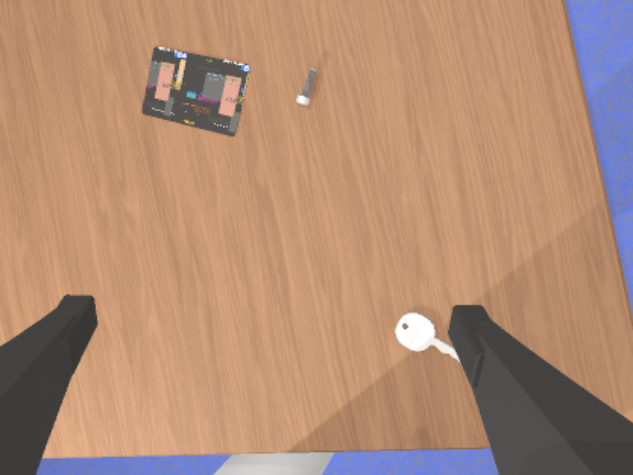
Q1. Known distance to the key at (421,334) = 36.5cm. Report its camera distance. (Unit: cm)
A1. You said it's 36.5cm.

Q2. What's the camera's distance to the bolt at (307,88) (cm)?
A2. It's 36.6cm away.

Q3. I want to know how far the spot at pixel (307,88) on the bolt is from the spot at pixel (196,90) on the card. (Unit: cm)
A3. I get 9cm.

